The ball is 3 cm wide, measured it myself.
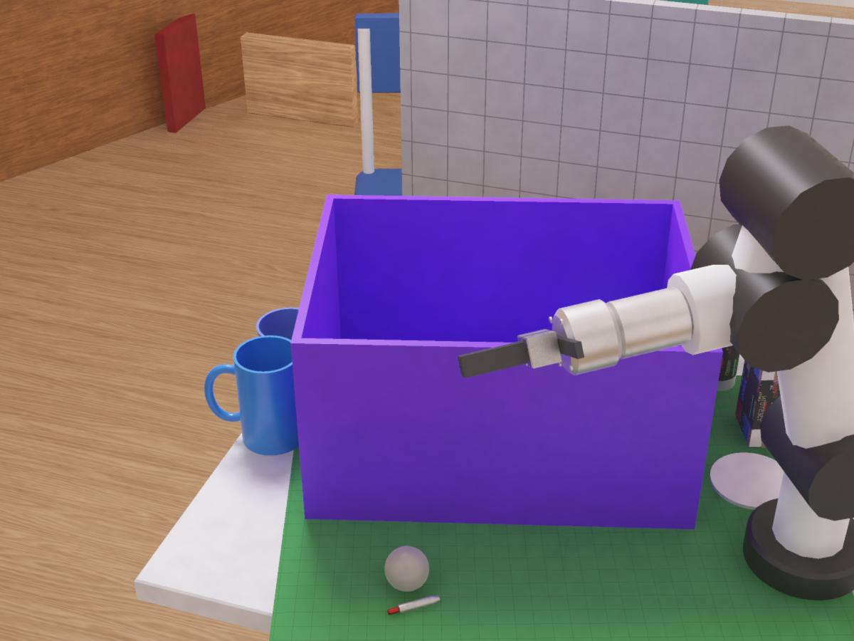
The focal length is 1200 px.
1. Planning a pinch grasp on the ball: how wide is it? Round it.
3 cm.
